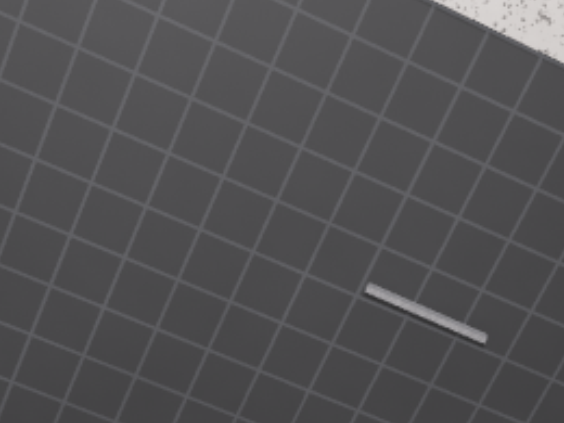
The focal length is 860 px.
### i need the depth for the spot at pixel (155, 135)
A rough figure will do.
about 23 centimeters

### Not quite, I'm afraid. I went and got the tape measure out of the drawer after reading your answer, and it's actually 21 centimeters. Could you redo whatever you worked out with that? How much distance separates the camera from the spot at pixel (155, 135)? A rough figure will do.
21 centimeters

